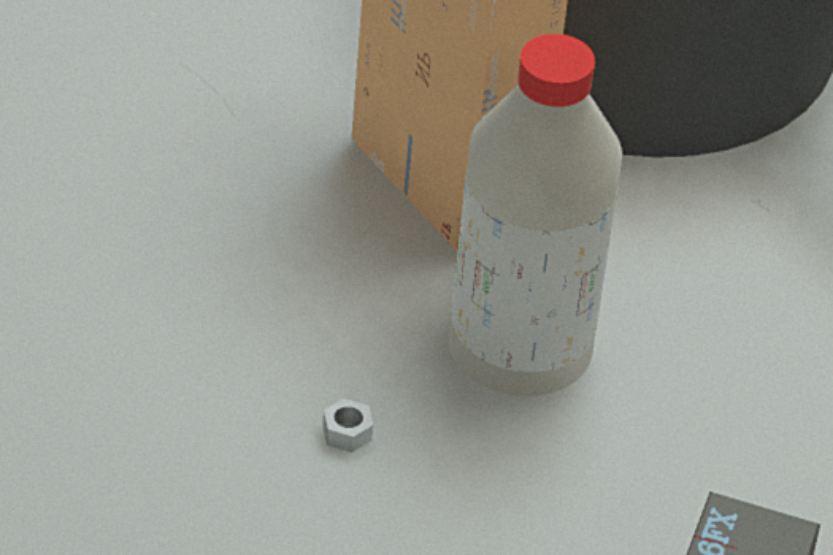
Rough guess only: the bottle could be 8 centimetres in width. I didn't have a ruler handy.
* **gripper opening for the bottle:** 6 centimetres
